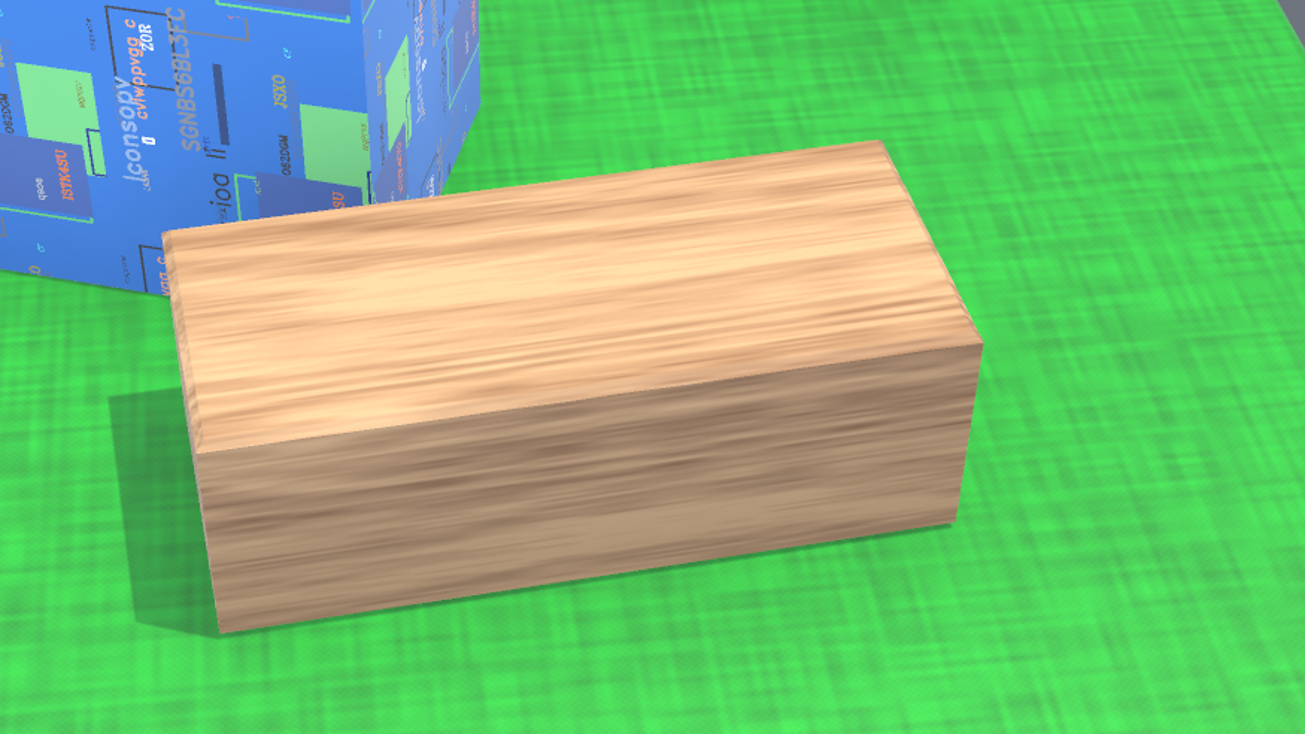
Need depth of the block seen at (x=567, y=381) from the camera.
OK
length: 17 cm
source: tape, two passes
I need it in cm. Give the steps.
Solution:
Real size = 17.0 cm (as stated)
Edge pixels: (188, 433), (968, 314)
Apparent size = sqrt((968 - 188)**2 + (433 - 314)**2) = 789 px
Focal length ~ 2540 px
Distance from the camera = focal length * real size / apparent size = 2540 * 17.0 / 789 = 54.7 cm
